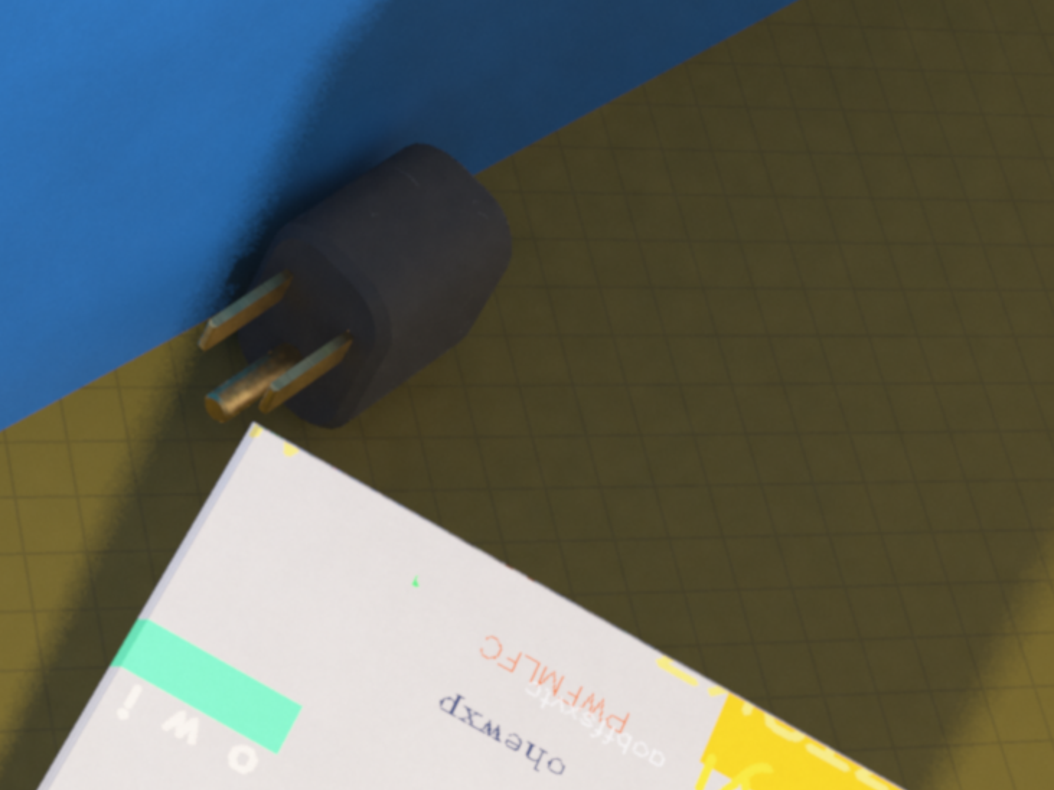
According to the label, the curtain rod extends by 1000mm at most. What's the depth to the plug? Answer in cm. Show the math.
Actual size ≈ 5.1 cm
Opposite edges: (205, 403), (492, 197)
Size in pixels = sqrt((492 - 205)^2 + (403 - 197)^2) = 353 px
Focal length ≈ 3480 px
Distance from the camera = focal length * actual size / size in pixels = 3480 * 5.1 / 353 = 50.3 cm
